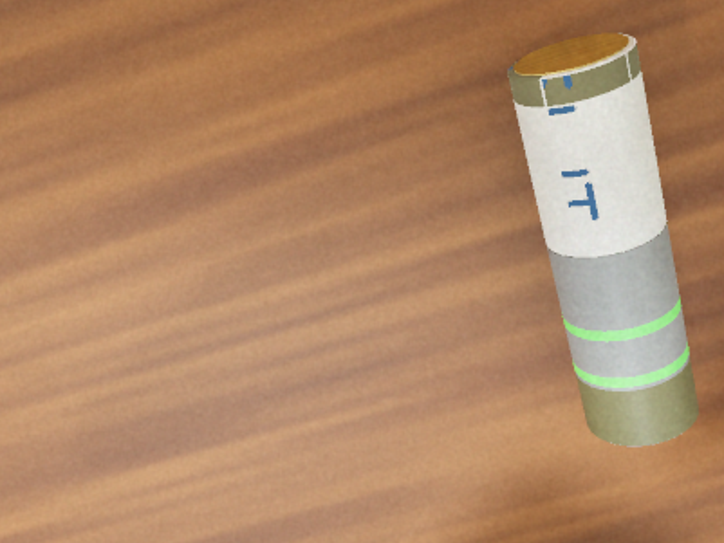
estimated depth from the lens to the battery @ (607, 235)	119 mm.
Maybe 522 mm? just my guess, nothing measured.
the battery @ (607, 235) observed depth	119 mm.
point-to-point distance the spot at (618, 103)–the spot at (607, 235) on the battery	15 mm.
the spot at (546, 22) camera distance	123 mm.
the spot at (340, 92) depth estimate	125 mm.
